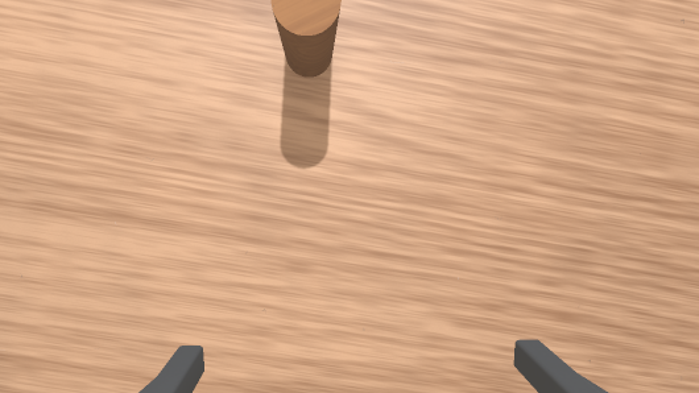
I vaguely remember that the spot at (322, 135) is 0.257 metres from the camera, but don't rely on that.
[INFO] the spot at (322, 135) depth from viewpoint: 0.252 metres
